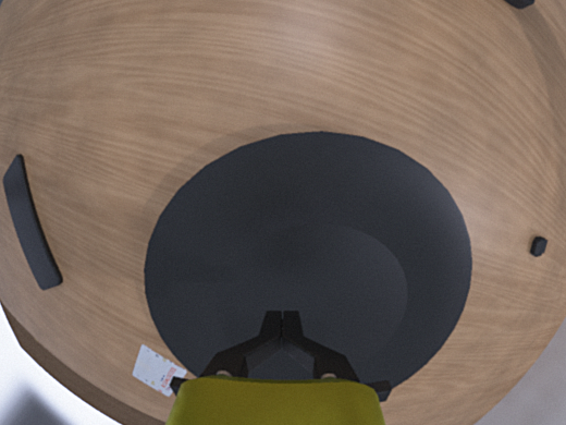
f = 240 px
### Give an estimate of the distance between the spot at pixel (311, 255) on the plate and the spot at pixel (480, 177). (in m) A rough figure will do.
A string stretched from the spot at pixel (311, 255) on the plate to the spot at pixel (480, 177) would measure 0.14 metres.

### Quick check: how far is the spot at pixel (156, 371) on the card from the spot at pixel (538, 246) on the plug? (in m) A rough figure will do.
Measured point to point, the spot at pixel (156, 371) on the card and the spot at pixel (538, 246) on the plug are 0.43 metres apart.

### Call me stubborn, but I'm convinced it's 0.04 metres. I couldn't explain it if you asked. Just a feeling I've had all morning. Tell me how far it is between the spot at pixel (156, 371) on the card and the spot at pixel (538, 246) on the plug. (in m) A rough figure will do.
A string stretched from the spot at pixel (156, 371) on the card to the spot at pixel (538, 246) on the plug would measure 0.43 metres.

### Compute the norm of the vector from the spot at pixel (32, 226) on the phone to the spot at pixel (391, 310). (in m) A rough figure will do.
The distance from the spot at pixel (32, 226) on the phone to the spot at pixel (391, 310) is 0.36 metres.

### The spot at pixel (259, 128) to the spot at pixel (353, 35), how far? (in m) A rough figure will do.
Taking depth into account, the spot at pixel (259, 128) and the spot at pixel (353, 35) are 0.09 metres apart.

